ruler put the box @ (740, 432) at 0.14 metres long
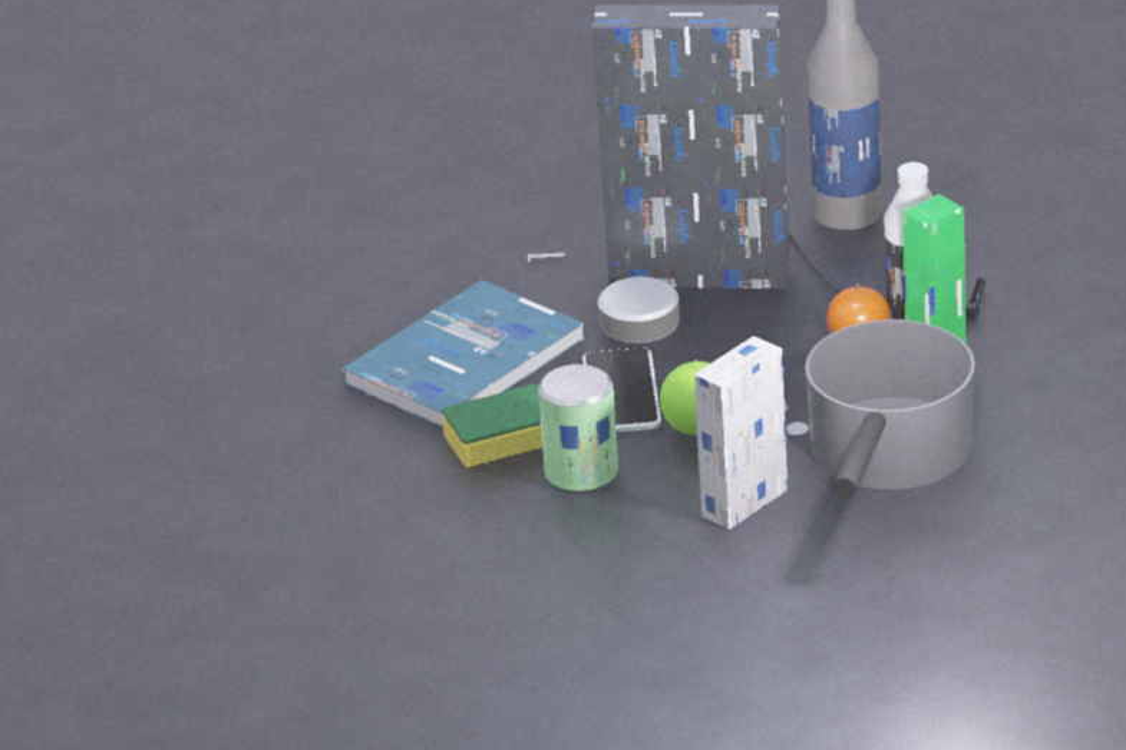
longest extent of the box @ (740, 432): 0.14 metres
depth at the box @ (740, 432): 3.49 metres
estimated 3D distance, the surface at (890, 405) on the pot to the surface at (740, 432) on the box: 0.21 metres
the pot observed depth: 3.65 metres
